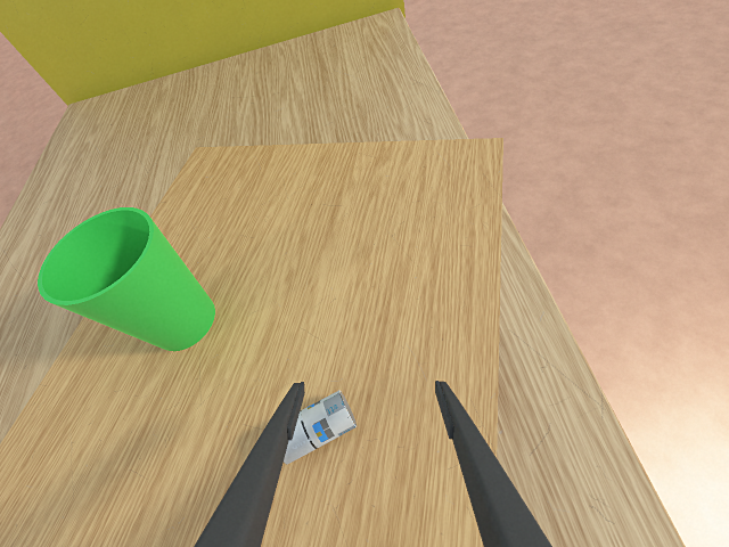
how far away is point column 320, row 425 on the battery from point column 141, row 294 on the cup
Looks like 145 millimetres.

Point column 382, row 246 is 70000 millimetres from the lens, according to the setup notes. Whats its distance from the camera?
70000 millimetres can't be right. It looks like about 339 millimetres.

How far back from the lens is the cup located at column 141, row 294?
That's 250 millimetres.

